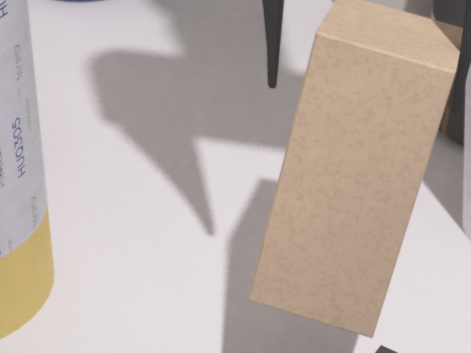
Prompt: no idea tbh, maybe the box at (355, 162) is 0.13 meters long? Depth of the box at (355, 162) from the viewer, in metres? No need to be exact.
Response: 0.38 meters

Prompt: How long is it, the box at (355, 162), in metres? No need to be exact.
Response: 0.11 meters

